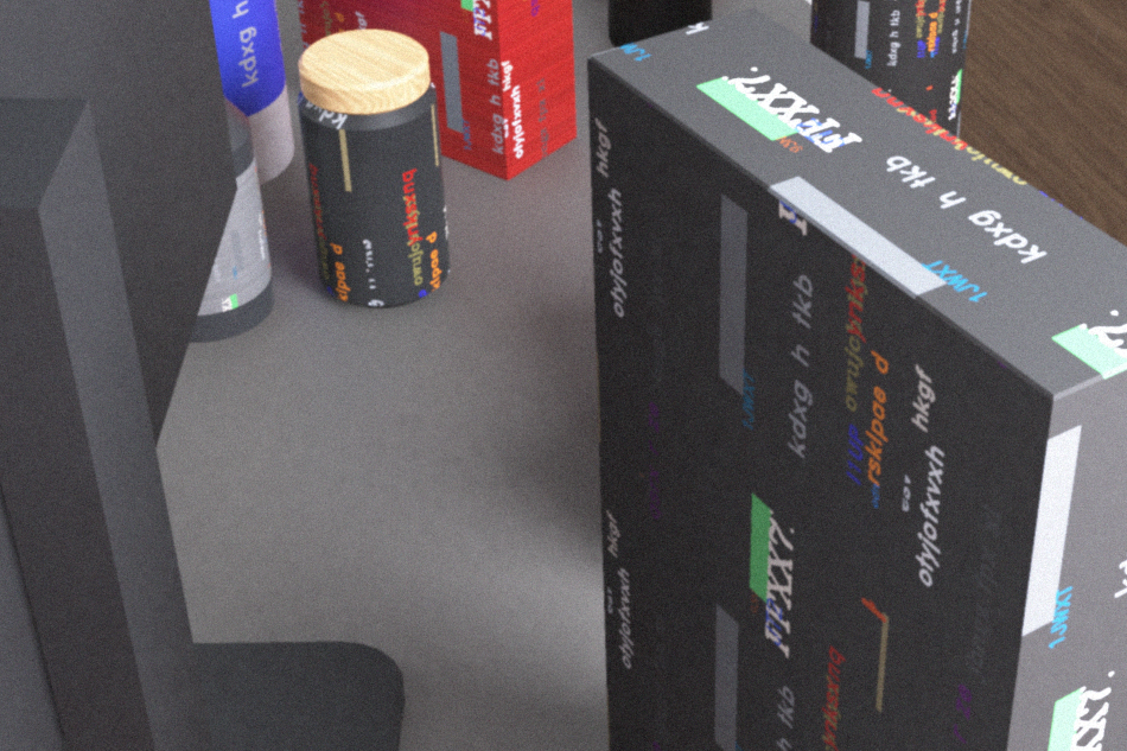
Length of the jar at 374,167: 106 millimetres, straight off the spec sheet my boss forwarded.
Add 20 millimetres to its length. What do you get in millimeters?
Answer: It works out to 126 millimetres.
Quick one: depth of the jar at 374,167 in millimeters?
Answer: Relative to the camera, the jar at 374,167 sits at a depth of 759 millimetres.
